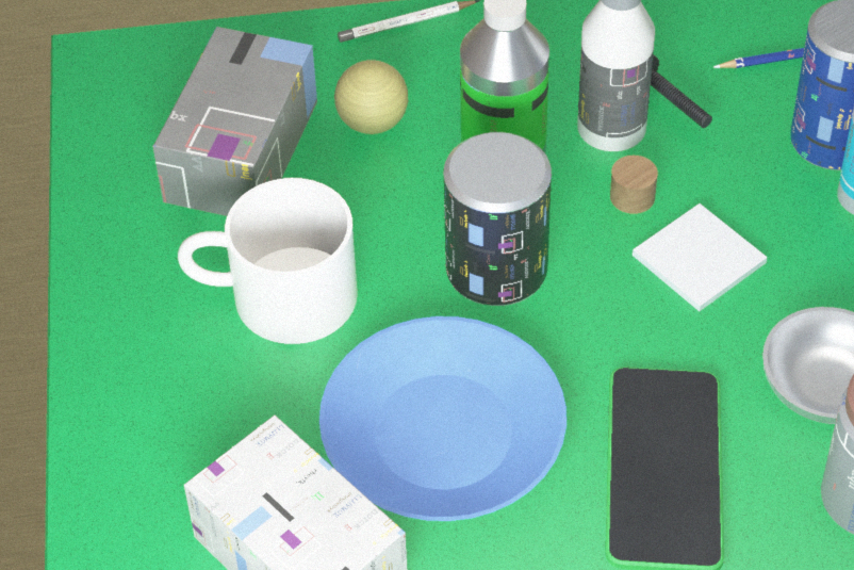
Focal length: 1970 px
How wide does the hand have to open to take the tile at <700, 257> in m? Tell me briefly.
Around 0.07 m, I'd say.

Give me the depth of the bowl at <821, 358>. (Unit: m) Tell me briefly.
About 1.36 m.

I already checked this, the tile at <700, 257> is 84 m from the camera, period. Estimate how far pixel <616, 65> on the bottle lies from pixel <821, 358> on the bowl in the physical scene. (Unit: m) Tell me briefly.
Around 0.26 m, point to point.

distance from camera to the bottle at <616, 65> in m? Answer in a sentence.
It's about 1.44 m away.

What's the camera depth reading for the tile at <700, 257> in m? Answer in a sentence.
That 84 m doesn't fit this picture. I'd estimate 1.42 m.

